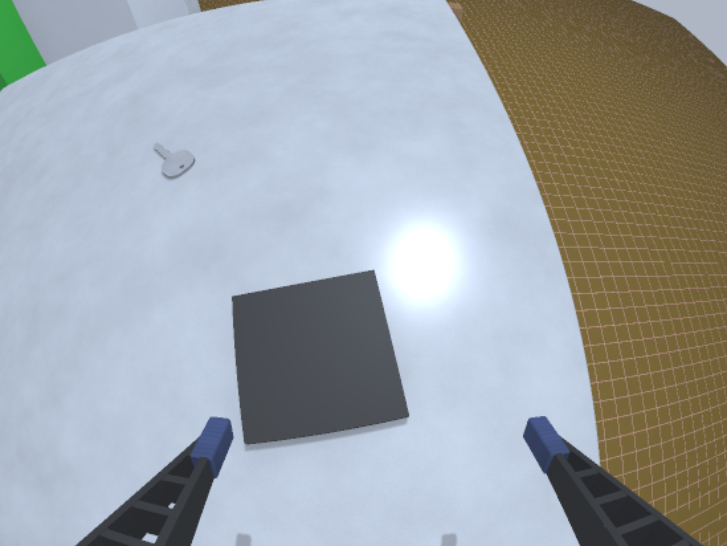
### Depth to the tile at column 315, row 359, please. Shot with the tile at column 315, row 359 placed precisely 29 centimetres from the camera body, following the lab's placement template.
29 centimetres

